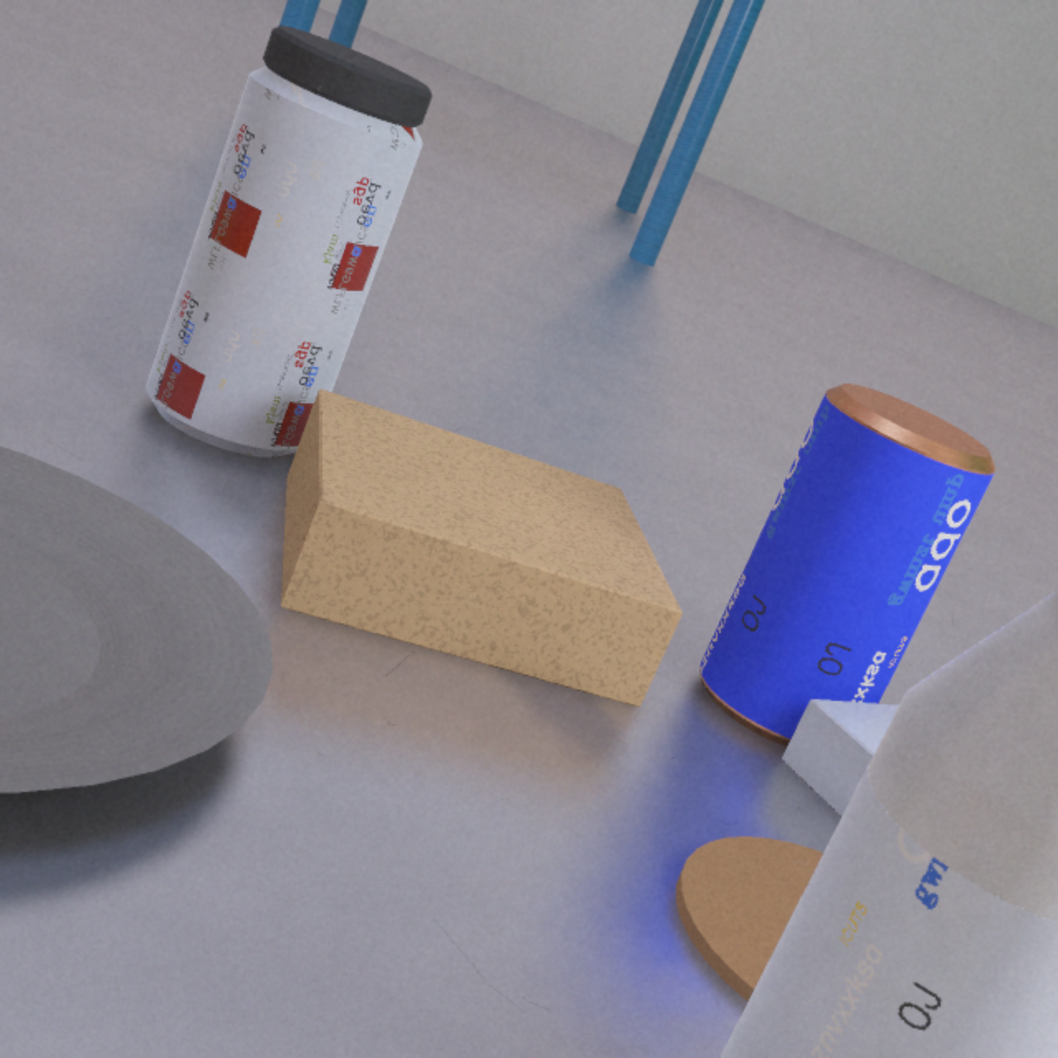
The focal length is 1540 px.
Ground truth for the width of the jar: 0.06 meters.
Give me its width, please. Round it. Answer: 0.06 meters.
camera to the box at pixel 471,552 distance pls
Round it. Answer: Roughly 0.46 meters.
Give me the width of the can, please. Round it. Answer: Roughly 0.06 meters.
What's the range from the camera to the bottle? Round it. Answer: Roughly 0.25 meters.
